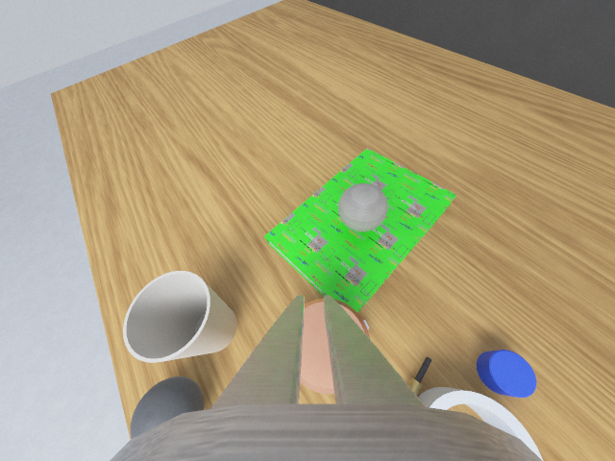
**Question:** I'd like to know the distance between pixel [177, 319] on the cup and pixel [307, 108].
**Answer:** around 504 millimetres

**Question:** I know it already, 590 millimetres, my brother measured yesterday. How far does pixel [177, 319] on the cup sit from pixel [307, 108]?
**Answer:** 590 millimetres

